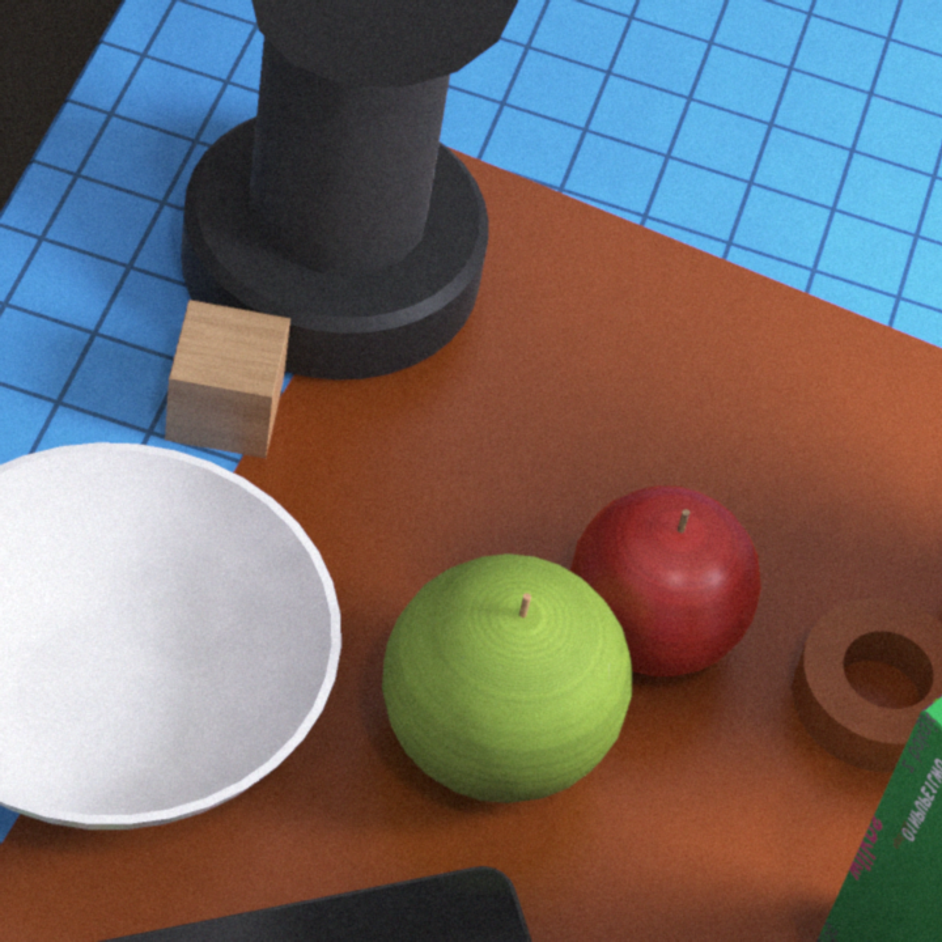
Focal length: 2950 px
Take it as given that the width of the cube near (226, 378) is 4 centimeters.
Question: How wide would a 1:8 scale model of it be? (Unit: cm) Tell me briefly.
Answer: Going by the figure you gave, it's 0.5 cm.

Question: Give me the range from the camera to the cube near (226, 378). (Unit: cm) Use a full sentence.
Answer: Measured from the camera, the cube near (226, 378) is 108.1 cm away.

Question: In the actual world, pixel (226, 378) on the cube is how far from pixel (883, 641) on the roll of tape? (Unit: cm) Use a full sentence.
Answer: The segment joining pixel (226, 378) on the cube and pixel (883, 641) on the roll of tape has a length of 26 cm.

